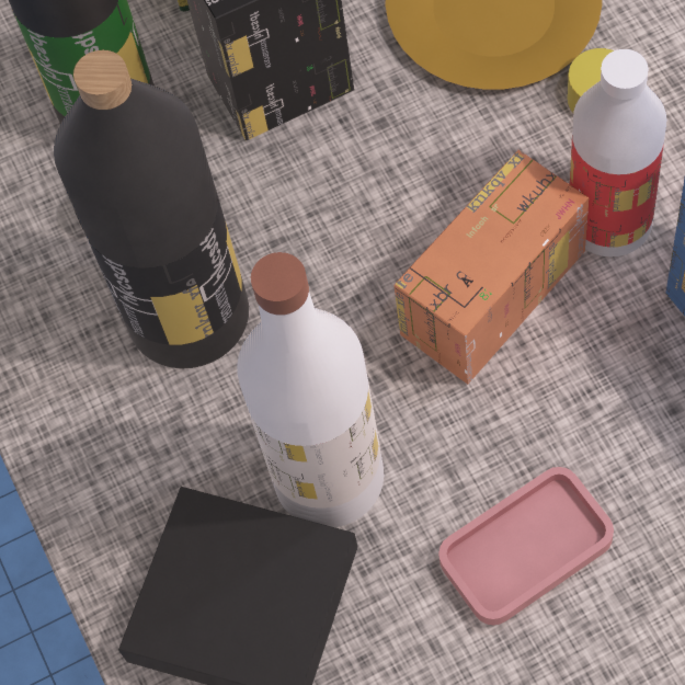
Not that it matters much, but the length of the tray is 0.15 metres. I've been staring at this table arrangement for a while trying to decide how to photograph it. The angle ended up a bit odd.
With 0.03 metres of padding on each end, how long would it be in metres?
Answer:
0.21 metres.
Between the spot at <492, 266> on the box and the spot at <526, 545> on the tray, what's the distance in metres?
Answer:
Around 0.25 metres.
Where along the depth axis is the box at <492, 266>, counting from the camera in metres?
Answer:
Around 1.68 metres.
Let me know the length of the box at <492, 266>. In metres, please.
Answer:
Around 0.21 metres.
